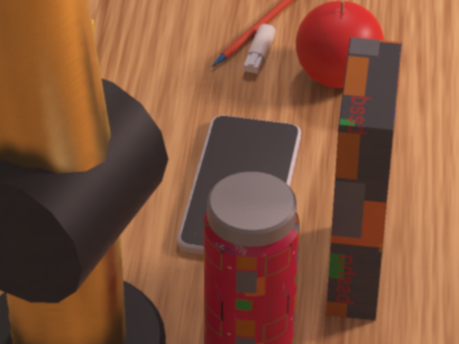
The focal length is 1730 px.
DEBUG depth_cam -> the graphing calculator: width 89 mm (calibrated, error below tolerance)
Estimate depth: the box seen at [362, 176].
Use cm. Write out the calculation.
Physical span ≈ 3.5 cm
Opposite edges: (335, 176), (388, 181)
Apparent span = sqrt((388 - 335)^2 + (181 - 176)^2) = 53 px
Distance = focal length * physical span / apparent span = 1730 * 3.5 / 53 = 114.2 cm
